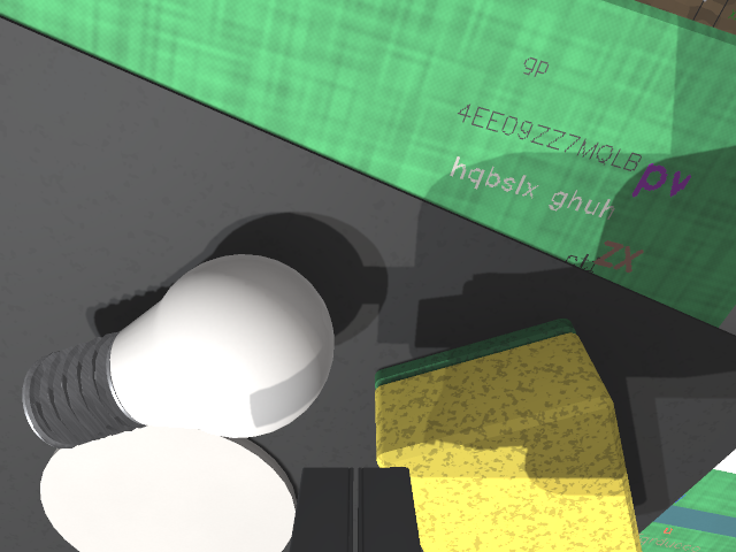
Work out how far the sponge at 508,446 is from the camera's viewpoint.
14.3 cm
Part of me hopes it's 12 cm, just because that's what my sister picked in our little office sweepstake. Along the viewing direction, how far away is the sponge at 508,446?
14.3 cm
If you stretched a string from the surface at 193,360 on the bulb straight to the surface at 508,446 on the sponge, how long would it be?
7.9 cm
